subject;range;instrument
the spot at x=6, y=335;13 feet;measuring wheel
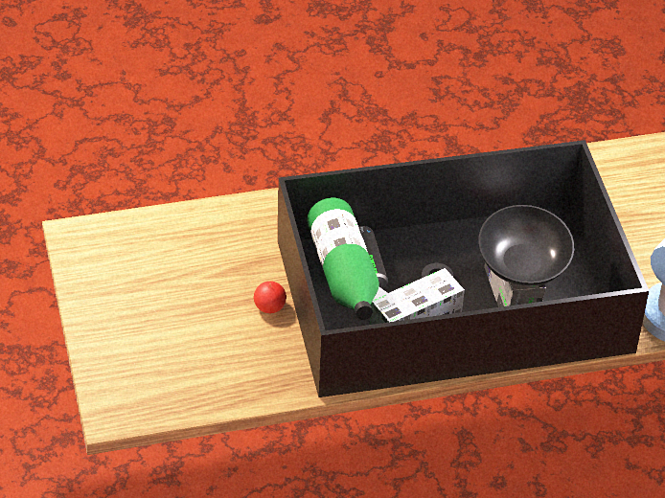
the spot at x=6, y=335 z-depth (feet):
13
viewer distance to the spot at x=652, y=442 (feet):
12.6
